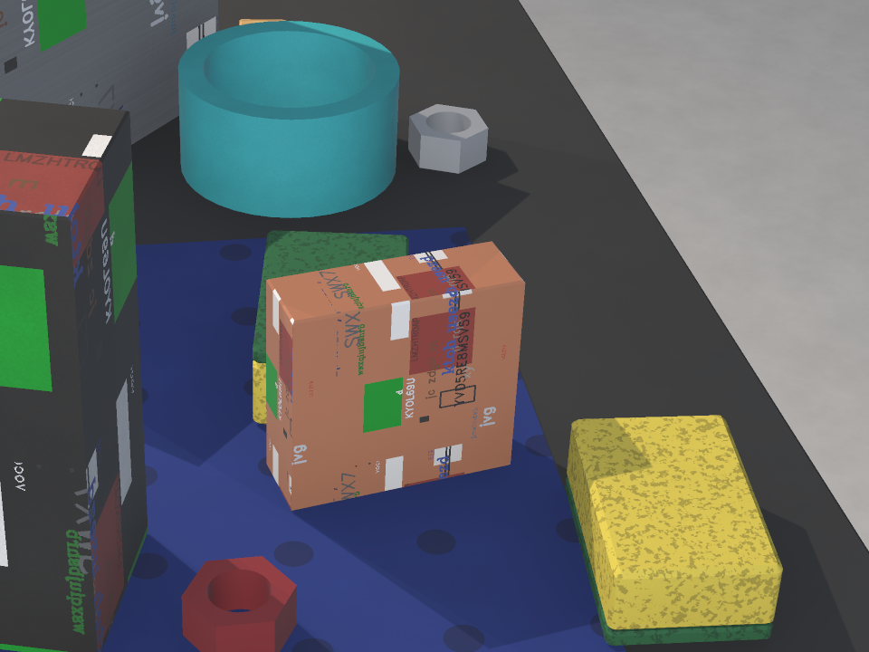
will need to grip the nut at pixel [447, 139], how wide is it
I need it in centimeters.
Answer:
3.6
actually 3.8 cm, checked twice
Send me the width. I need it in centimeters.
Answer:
3.8
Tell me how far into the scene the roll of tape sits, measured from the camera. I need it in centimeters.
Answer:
90.5
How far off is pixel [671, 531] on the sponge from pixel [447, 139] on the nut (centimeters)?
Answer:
31.7
